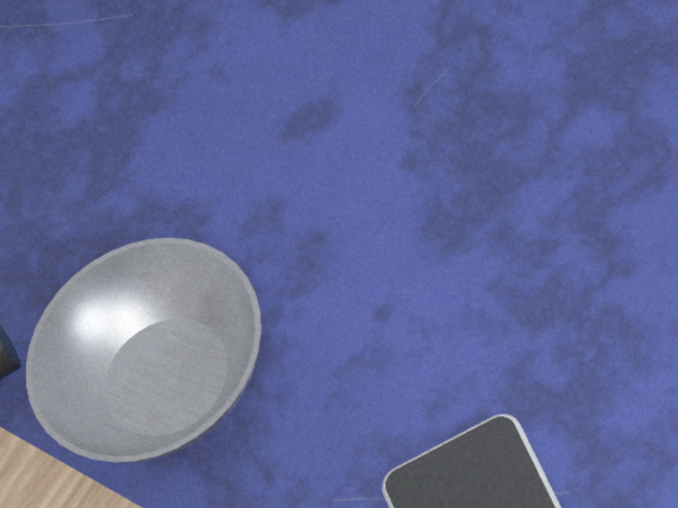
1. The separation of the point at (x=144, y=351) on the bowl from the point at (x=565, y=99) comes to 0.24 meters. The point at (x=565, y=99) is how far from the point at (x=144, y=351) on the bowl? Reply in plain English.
The point at (x=144, y=351) on the bowl and the point at (x=565, y=99) are 0.24 meters apart.
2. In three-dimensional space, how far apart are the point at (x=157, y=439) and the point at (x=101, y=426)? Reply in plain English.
Measured point to point, the point at (x=157, y=439) and the point at (x=101, y=426) are 0.03 meters apart.
